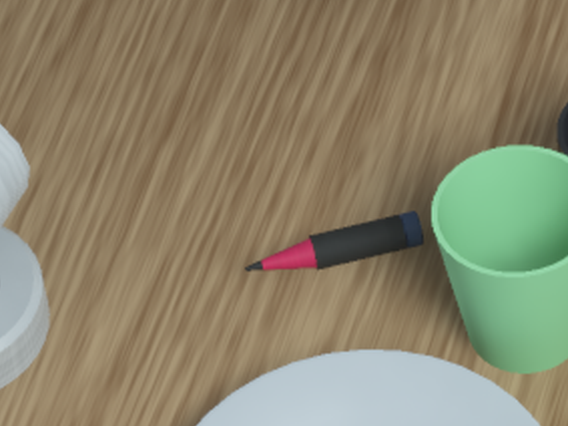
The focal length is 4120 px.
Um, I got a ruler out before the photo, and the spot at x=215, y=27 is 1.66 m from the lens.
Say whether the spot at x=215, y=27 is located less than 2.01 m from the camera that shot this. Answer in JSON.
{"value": true}

